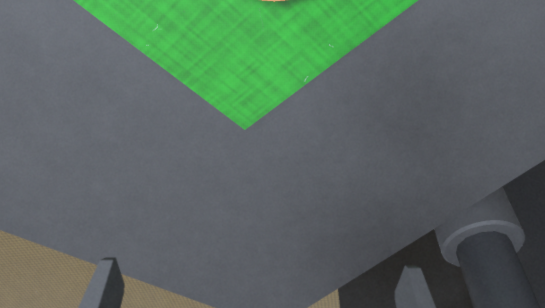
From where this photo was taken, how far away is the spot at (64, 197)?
Approximately 51.8cm
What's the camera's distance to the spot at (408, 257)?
Approximately 78.2cm
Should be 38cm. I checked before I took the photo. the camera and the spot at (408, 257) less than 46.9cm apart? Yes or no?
Yes
